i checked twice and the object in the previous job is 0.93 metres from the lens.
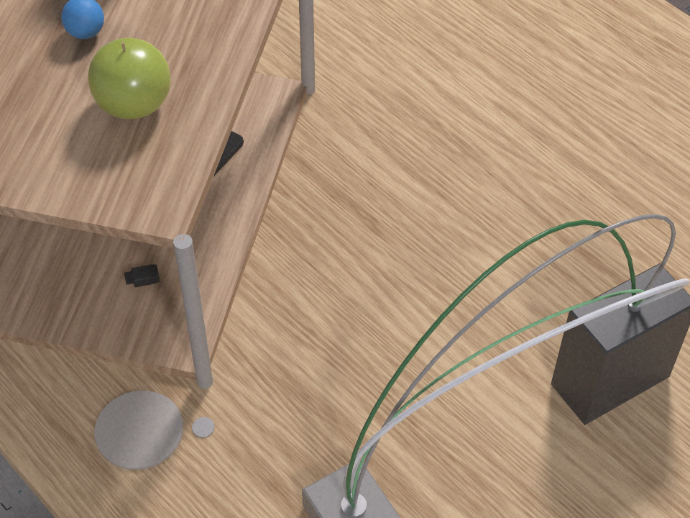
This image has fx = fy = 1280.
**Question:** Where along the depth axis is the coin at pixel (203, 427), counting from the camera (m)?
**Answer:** about 1.32 metres

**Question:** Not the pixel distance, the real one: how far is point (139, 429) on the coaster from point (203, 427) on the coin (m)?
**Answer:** about 0.07 metres

